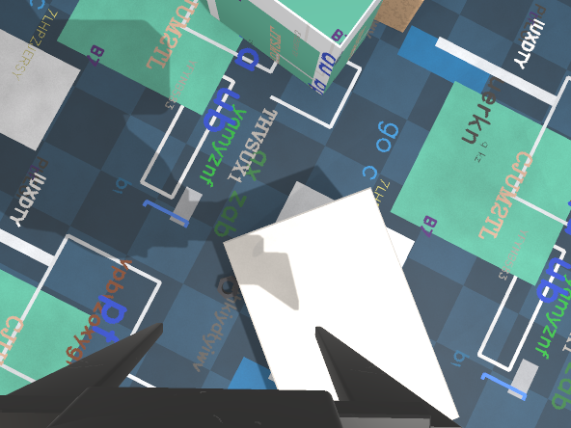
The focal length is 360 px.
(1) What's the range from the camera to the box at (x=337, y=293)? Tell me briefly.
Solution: Maybe 17.7 cm.
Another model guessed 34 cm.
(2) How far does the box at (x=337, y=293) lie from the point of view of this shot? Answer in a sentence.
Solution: The depth is 17.7 cm.
